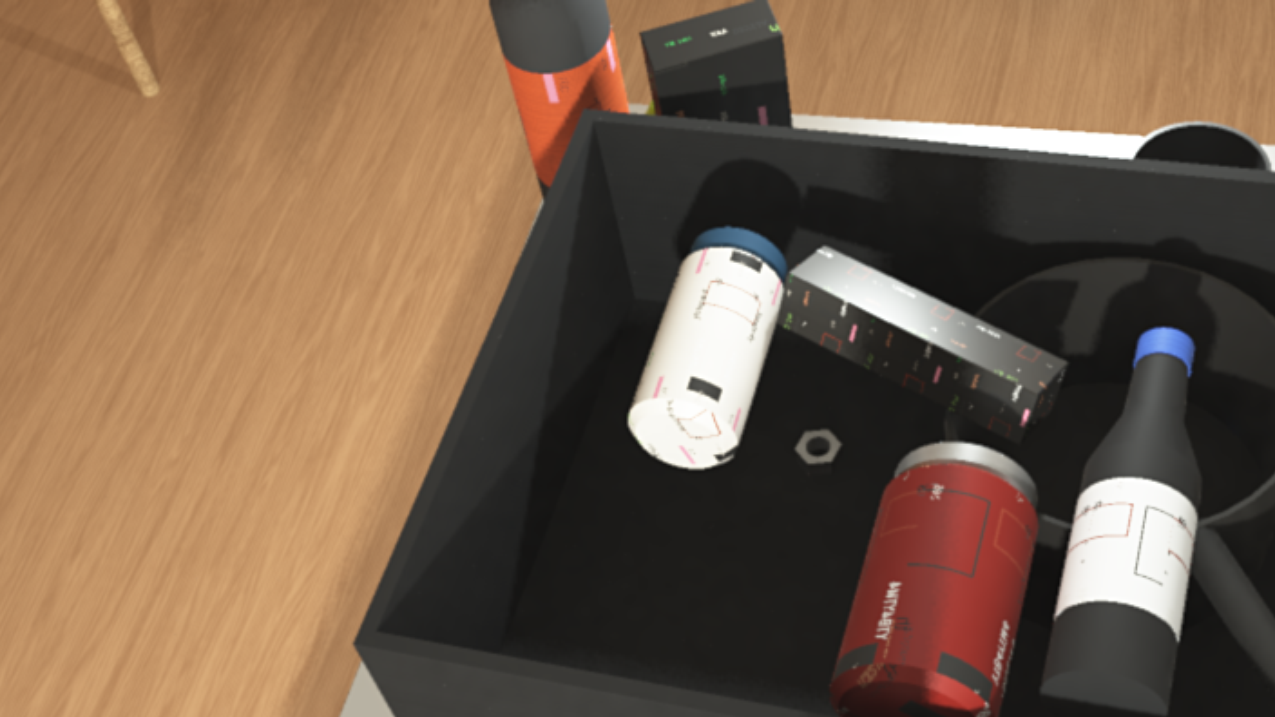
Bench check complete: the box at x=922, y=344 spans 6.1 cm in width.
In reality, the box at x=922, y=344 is 6.1 cm wide.
